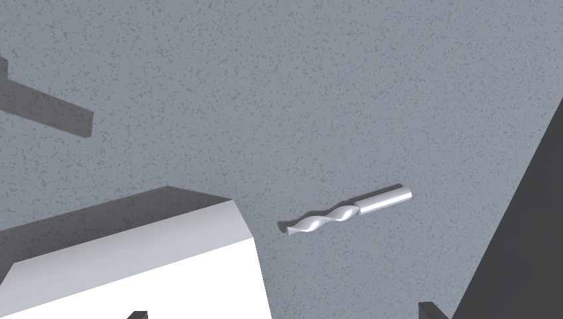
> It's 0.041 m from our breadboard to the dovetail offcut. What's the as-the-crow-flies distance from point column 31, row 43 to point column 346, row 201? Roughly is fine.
0.23 m
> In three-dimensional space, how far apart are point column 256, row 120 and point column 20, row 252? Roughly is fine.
0.17 m
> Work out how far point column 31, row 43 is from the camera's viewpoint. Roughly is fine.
0.23 m
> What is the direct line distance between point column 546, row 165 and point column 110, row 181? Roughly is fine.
0.61 m
